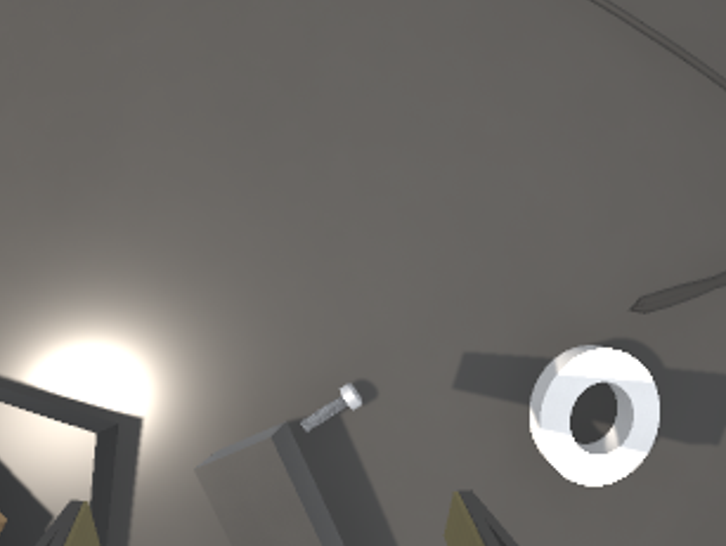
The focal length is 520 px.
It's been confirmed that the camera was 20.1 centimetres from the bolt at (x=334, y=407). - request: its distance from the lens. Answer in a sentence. You said it's 20.1 centimetres.
